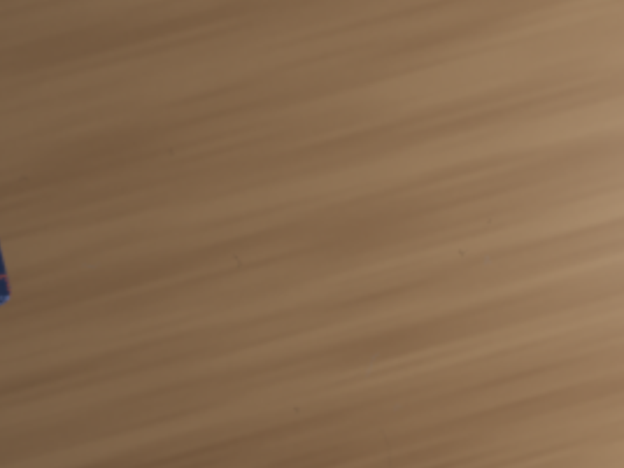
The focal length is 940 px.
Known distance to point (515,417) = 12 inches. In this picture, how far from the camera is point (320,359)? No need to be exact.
12 inches.

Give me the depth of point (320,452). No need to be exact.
12 inches.

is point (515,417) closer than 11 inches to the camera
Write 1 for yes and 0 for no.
0

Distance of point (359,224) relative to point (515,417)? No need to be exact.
3 inches.

